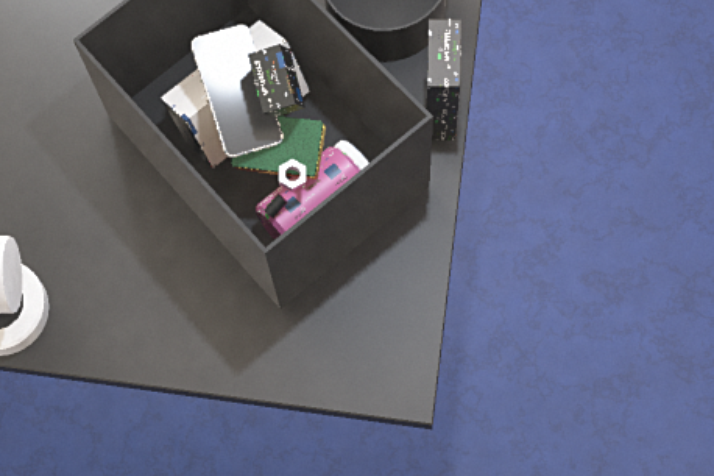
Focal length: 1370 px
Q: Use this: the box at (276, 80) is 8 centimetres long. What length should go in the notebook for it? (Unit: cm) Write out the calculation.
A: Real size ≈ 8.0 cm (your figure)
No estimate is needed, so the answer is 8.0 cm.
